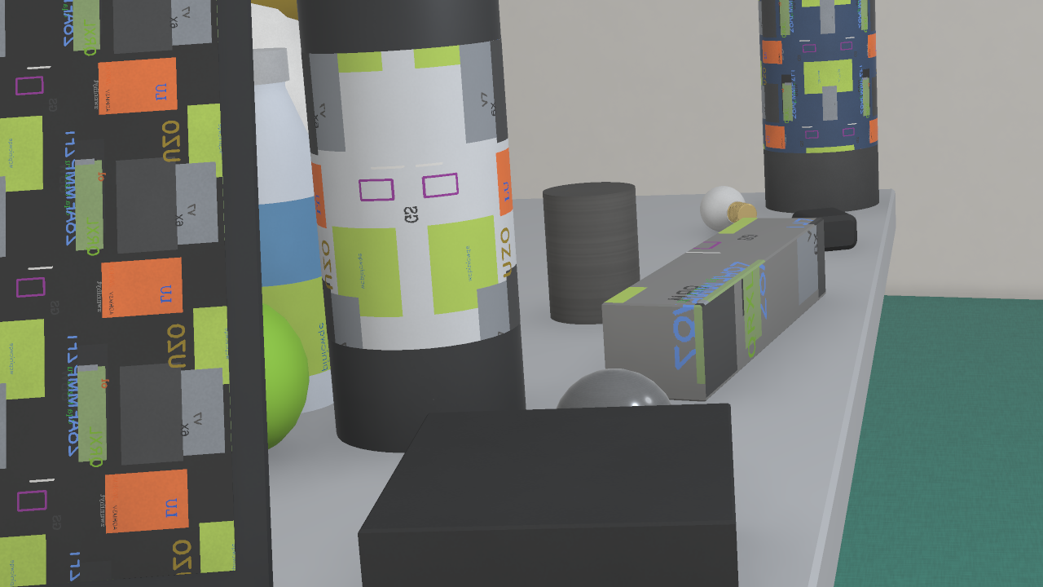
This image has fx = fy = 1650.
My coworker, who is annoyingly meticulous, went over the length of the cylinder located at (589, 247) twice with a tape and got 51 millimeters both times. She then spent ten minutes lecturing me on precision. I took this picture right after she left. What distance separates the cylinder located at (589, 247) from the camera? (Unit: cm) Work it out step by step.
Physical size ≈ 5.1 cm (from the question)
Endpoints: (588, 182), (597, 324)
Apparent size = sqrt((597 - 588)^2 + (324 - 182)^2) = 142 px
Depth = focal length * physical size / apparent size = 1650 * 5.1 / 142 = 59.3 cm
